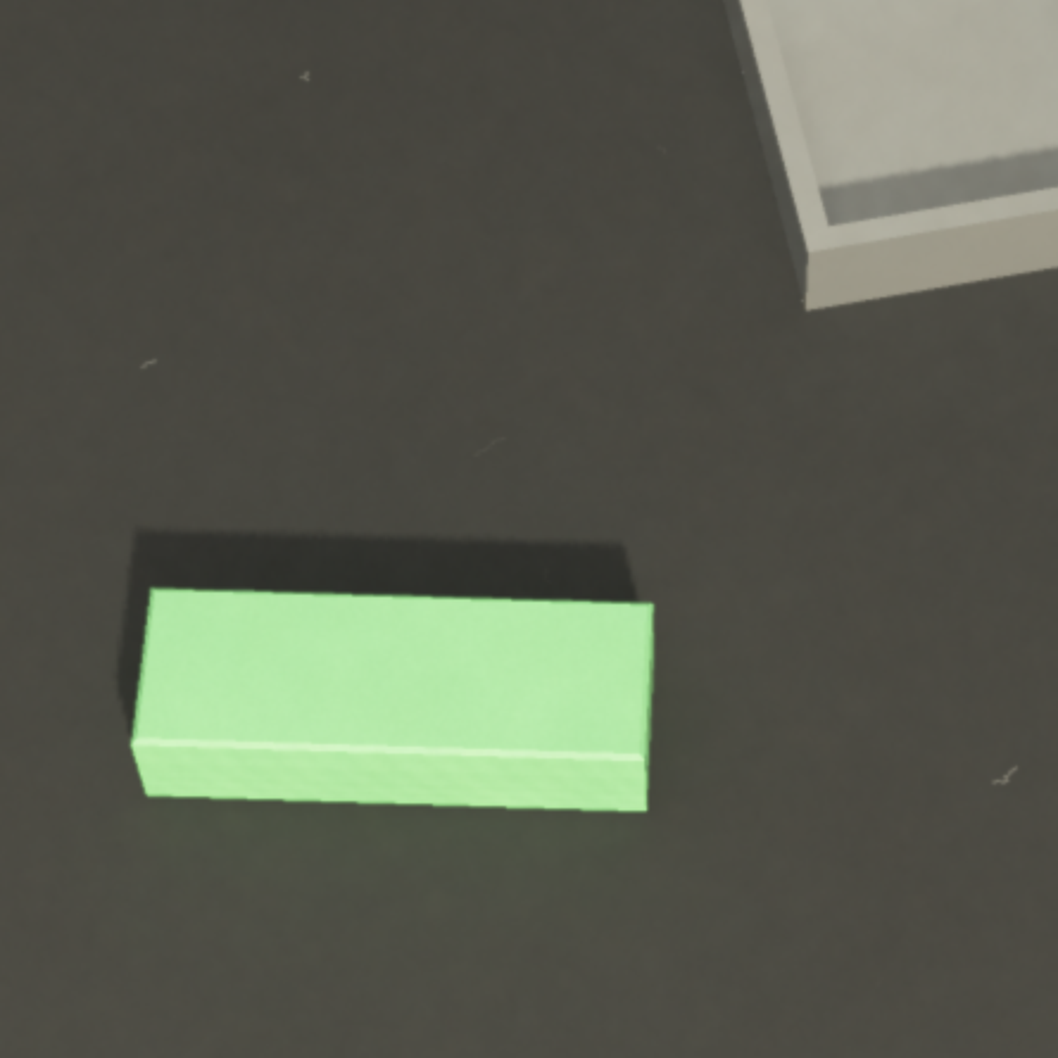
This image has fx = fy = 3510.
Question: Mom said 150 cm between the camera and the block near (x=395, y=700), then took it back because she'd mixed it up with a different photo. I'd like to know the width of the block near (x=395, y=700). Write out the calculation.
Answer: Distance ≈ 55.9 cm
Edge pixels: (389, 802), (395, 598)
Span in pixels = √((395 − 389)² + (802 − 598)²) = 204 px
True span = distance × span in pixels ÷ focal length = 55.9 × 204 ÷ 3510 = 3.2 cm
